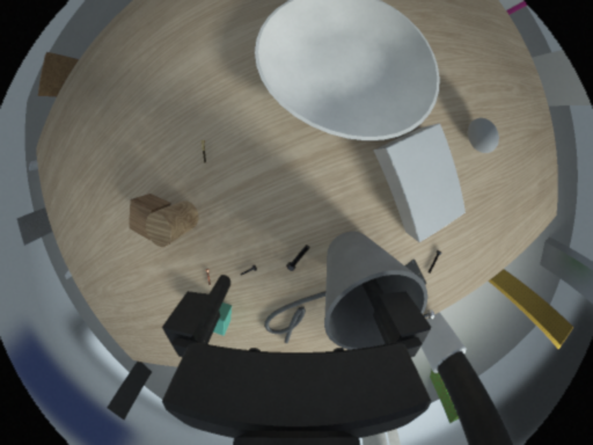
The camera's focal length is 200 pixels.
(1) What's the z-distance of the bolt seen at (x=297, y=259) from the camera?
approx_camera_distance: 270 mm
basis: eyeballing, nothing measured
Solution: 208 mm
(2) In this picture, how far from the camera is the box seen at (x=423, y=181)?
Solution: 153 mm
